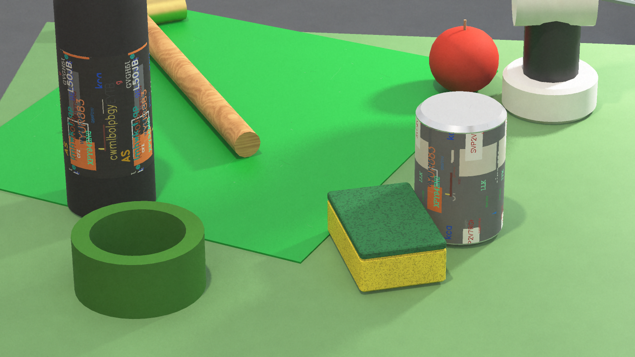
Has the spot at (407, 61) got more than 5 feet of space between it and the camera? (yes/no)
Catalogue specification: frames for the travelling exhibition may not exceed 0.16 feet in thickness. yes
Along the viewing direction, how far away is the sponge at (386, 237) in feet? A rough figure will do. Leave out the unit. 5
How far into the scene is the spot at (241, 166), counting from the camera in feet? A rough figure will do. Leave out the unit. 6
